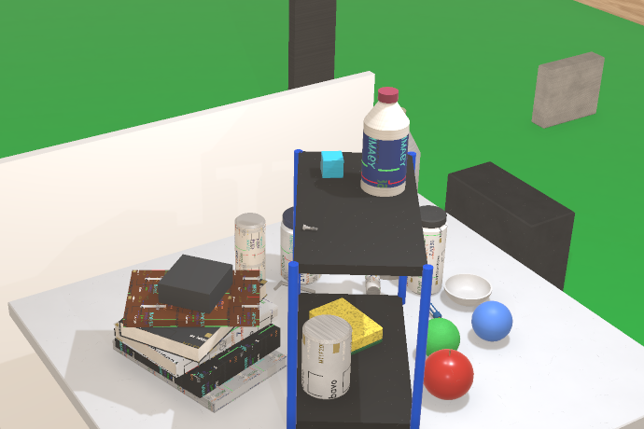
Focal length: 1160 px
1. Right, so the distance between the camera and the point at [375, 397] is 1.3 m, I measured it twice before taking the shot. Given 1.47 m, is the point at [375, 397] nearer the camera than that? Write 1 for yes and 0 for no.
1
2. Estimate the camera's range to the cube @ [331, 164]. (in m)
1.31 m
